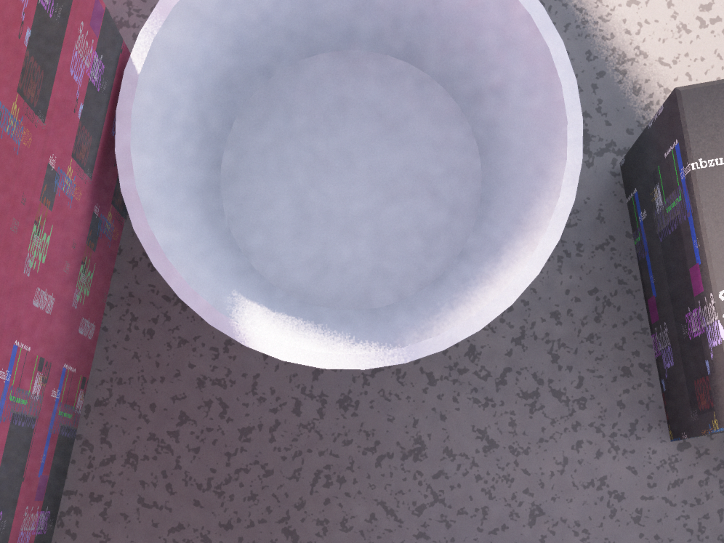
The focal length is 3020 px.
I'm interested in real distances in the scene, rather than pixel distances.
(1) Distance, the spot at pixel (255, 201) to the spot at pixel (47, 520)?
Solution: Around 8.4 cm.
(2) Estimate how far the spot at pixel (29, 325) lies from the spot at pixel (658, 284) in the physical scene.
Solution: Around 15.3 cm.
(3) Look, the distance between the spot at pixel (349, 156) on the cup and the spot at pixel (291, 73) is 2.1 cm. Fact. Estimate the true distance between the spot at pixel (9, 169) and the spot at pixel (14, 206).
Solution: Around 1.6 cm.
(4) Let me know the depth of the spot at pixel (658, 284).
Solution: Around 59 cm.
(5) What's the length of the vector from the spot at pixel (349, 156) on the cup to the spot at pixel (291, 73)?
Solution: 2.1 cm.
